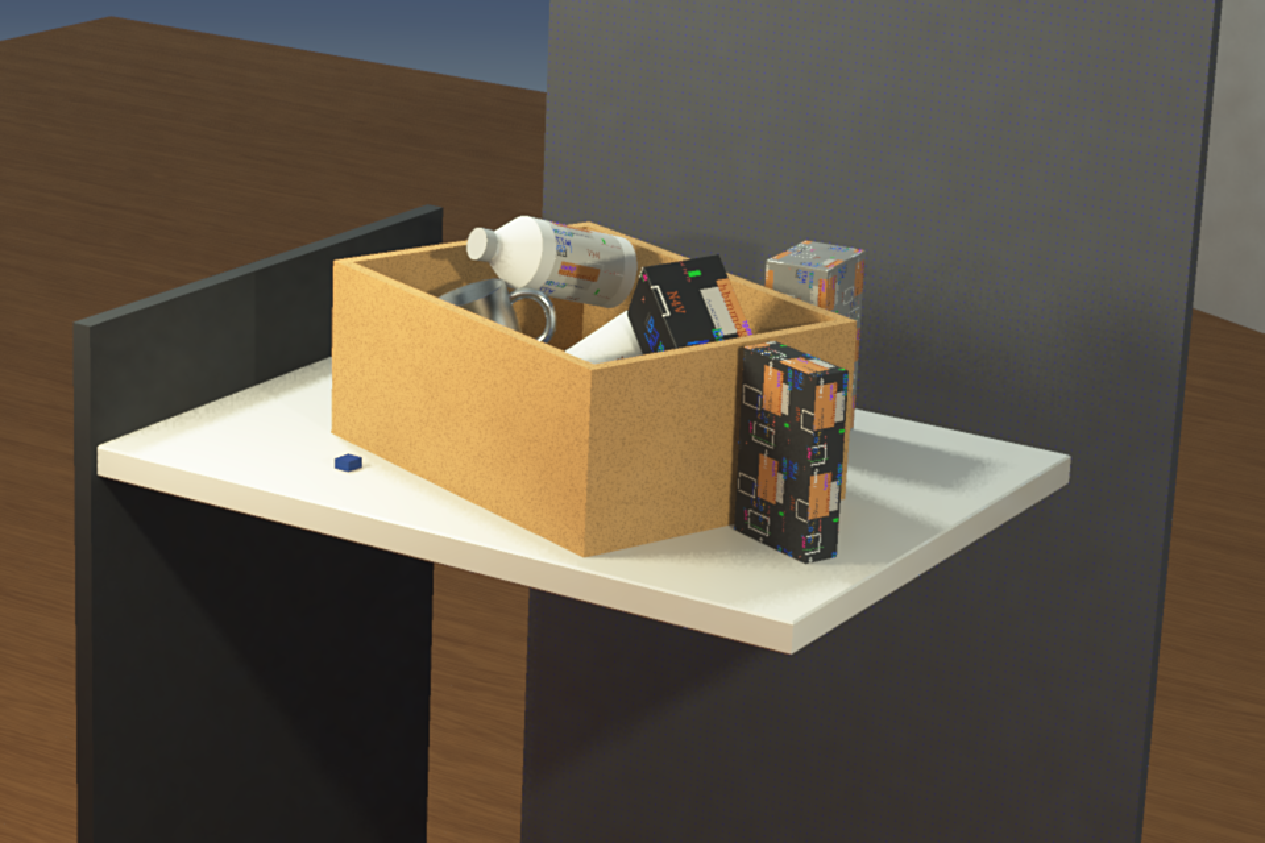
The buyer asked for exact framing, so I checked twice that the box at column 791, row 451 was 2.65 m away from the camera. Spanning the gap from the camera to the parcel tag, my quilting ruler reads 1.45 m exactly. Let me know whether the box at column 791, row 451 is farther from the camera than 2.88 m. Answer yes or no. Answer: No.
